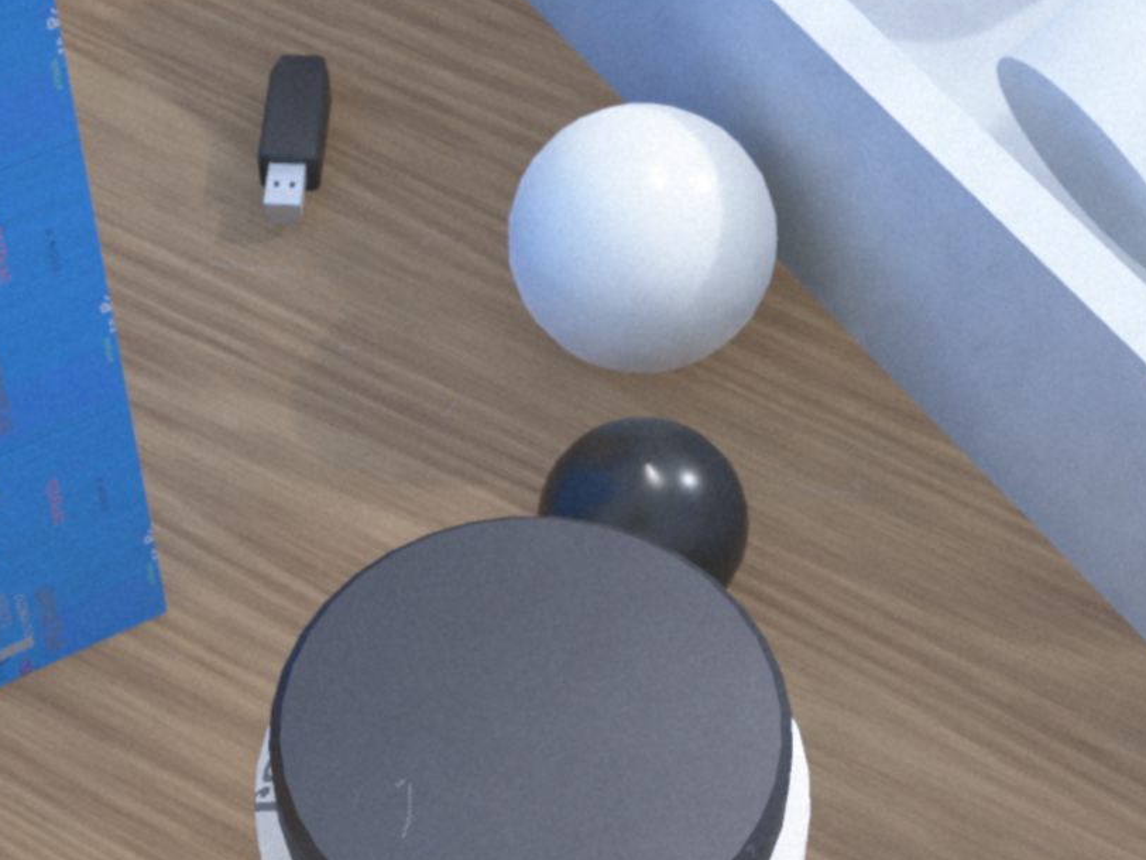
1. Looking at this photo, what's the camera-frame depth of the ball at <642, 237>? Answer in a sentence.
The camera sees the ball at <642, 237> at a depth of 65.7 cm.
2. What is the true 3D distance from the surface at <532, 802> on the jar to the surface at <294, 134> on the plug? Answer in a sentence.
As the crow flies, the surface at <532, 802> on the jar to the surface at <294, 134> on the plug is 26.9 cm.
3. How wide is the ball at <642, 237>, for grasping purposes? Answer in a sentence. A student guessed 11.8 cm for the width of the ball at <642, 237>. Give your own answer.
For the ball at <642, 237>, the width is 5.5 cm.
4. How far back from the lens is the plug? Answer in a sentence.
Seen from the camera, the plug lies at a depth of 72.6 cm.
